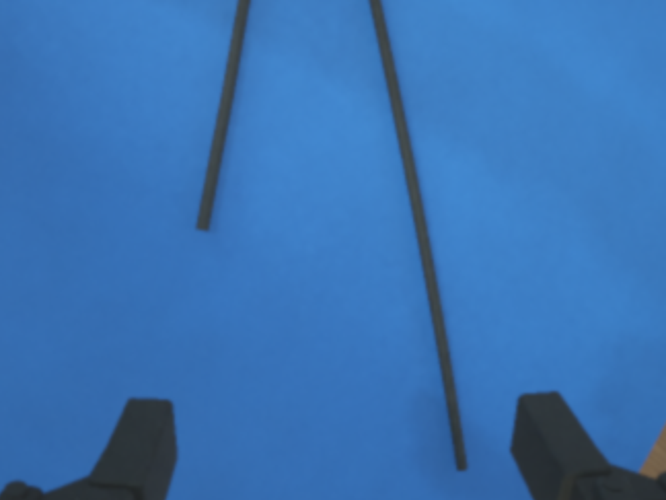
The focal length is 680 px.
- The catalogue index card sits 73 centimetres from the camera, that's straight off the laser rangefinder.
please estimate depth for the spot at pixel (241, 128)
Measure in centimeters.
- 30.6 centimeters
